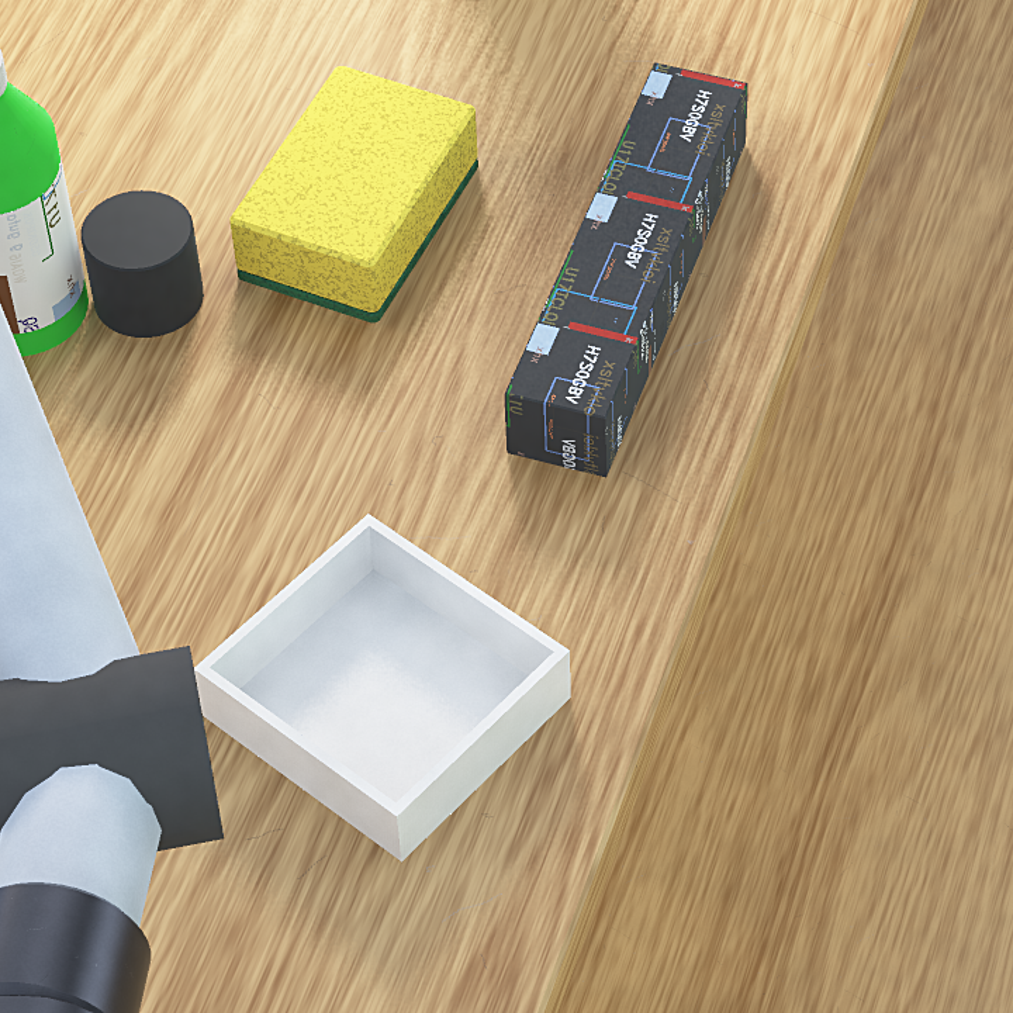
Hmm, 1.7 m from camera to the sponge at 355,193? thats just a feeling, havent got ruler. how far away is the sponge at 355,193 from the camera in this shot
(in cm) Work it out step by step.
Actual span ≈ 11.5 cm
Opposite edges: (288, 295), (420, 90)
Apparent span = √((420 - 288)² + (295 - 90)²) = 244 px
Focal length ≈ 3170 px
Distance = focal length · actual span / apparent span = 3170 · 11.5 / 244 = 149.4 cm
